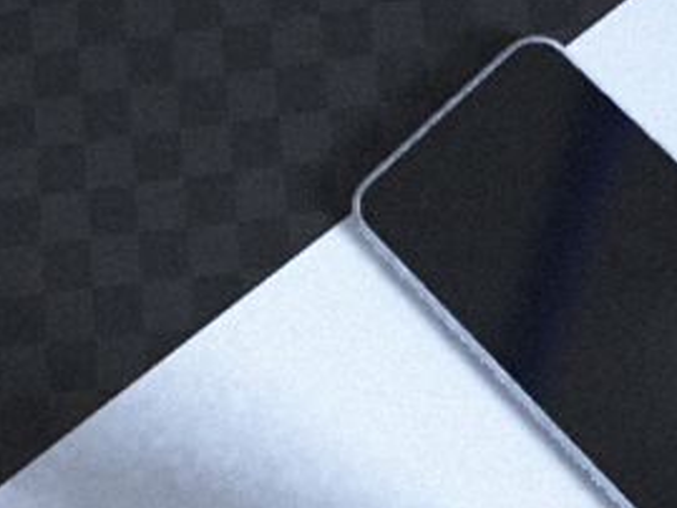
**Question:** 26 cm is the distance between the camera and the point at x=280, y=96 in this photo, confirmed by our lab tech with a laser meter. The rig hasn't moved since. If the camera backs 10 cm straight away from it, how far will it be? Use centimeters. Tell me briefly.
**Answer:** It works out to 36 cm.

